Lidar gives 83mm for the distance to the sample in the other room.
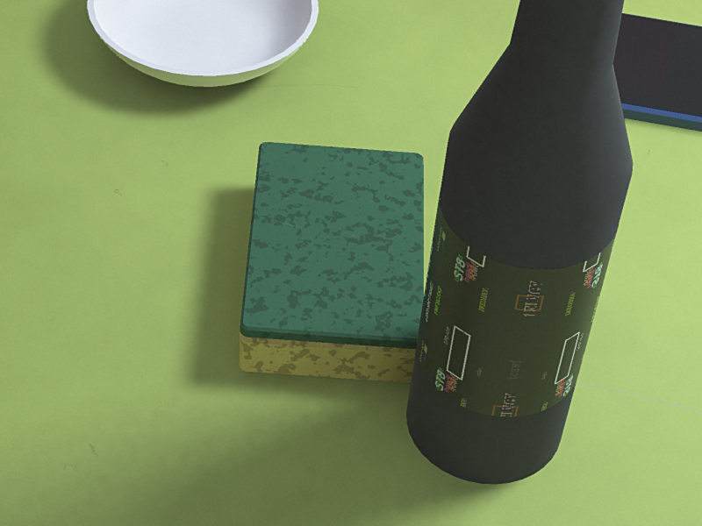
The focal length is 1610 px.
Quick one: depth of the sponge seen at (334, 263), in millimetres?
631mm
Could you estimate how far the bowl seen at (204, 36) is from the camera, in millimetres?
761mm
